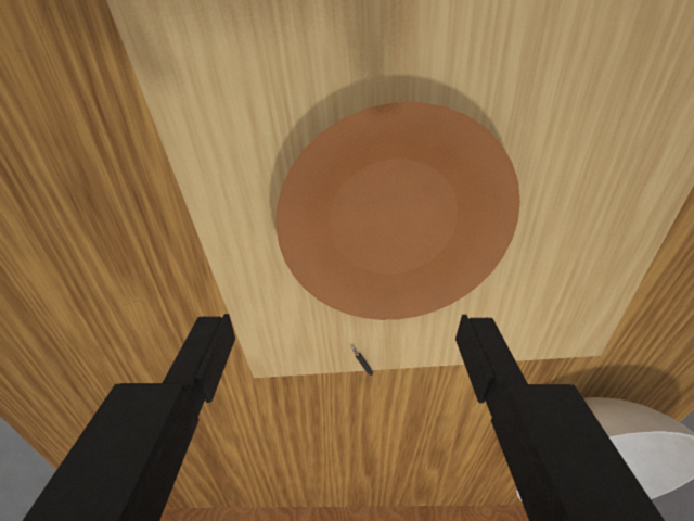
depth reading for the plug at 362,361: 32.9 cm
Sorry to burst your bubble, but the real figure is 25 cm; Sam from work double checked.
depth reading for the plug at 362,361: 25 cm
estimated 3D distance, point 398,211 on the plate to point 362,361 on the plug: 12.8 cm
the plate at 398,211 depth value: 18.1 cm
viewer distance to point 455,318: 23.2 cm
